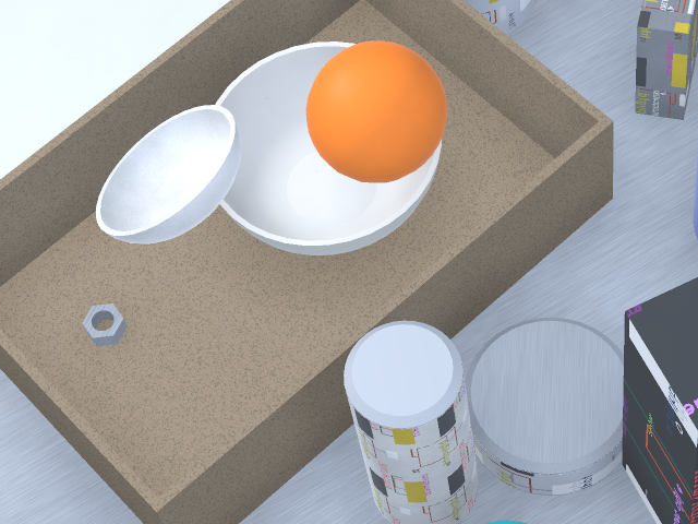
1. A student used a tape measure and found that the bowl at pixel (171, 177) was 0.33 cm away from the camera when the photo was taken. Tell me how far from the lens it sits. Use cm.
It looks closer to 104.6 cm, so I'd double-check that 0.33 cm.
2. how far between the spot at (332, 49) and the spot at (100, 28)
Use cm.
131.9 cm
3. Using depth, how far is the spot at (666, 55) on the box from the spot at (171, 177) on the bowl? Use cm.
26.6 cm
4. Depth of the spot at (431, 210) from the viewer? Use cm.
107.1 cm
